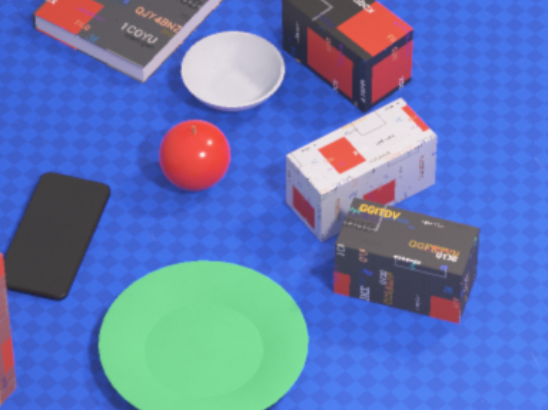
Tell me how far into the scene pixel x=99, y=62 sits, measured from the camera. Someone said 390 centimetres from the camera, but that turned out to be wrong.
Maybe 323 centimetres.
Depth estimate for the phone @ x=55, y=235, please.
About 307 centimetres.
